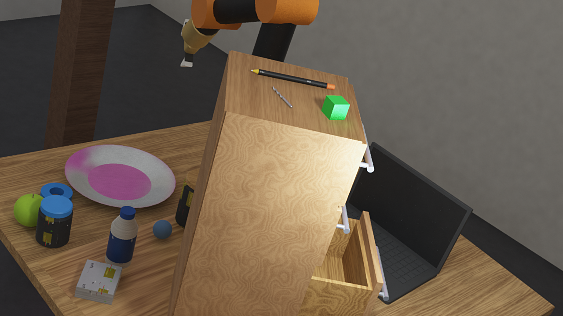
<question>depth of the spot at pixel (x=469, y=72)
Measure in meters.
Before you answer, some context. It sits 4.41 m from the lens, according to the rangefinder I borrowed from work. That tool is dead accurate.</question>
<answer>The camera is 4.41 m from the spot at pixel (x=469, y=72).</answer>
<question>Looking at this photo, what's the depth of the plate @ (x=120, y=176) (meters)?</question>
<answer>2.1 m from the camera.</answer>
